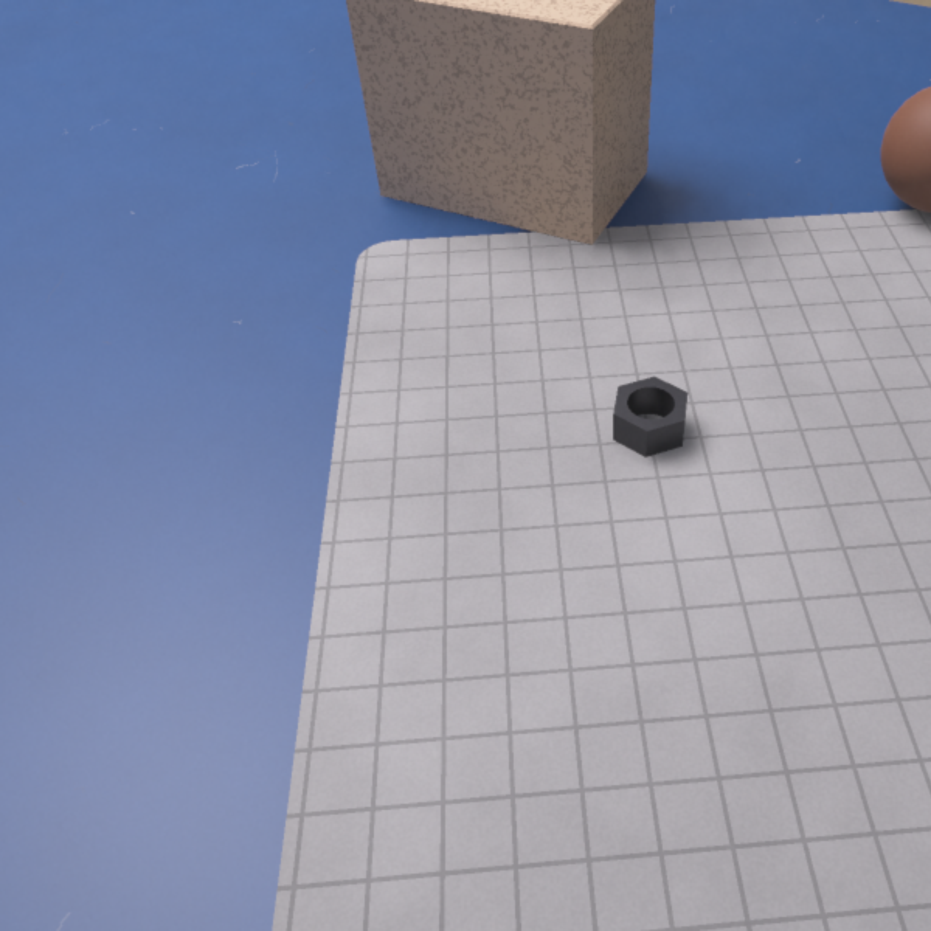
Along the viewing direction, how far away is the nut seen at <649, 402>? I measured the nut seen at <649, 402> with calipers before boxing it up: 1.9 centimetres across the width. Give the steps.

Actual span = 1.9 cm (given)
Edge pixels: (613, 413), (684, 420)
Span in the image = √((684 - 613)² + (420 - 413)²) = 71 px
Focal length ≈ 940 px
Distance from the camera = focal length · actual span / span in the image = 940 · 1.9 / 71 = 25.2 cm
